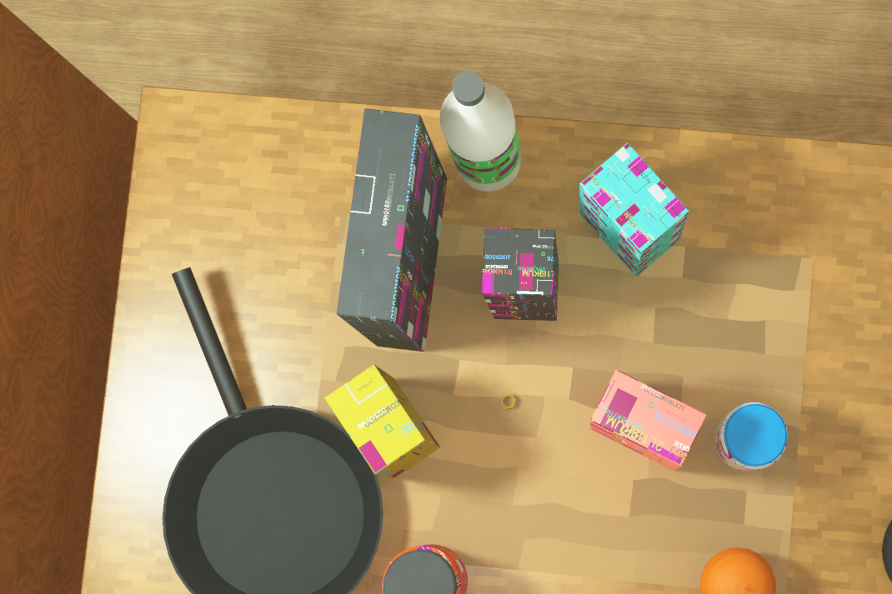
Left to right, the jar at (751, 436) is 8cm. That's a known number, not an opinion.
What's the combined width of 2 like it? Going by the figure you gave, it's 16cm.
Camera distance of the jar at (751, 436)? 166cm.
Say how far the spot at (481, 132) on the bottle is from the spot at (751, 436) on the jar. Straight line: 44cm.
